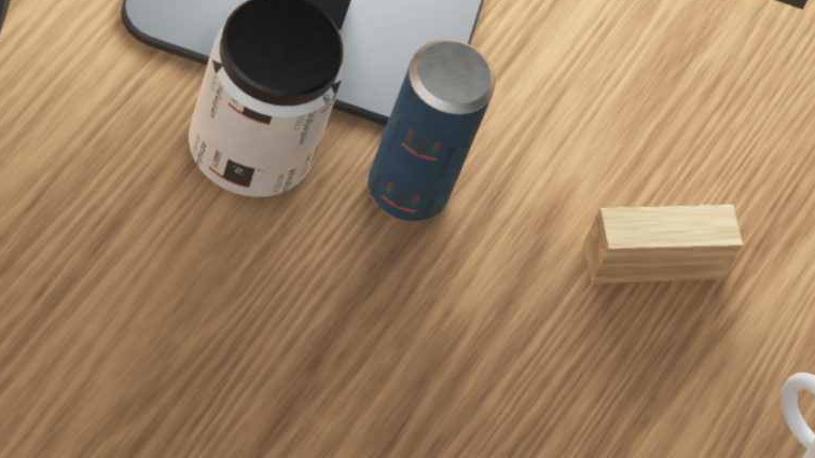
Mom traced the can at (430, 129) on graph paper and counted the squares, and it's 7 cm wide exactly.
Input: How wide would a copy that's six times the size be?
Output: 42 cm
